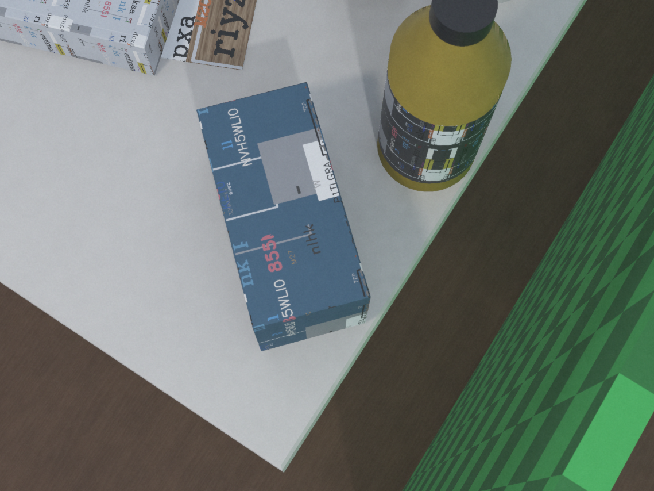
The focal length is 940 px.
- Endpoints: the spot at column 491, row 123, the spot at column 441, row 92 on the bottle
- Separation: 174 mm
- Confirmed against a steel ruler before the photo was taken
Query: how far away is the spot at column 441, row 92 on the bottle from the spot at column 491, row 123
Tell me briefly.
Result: 174 mm
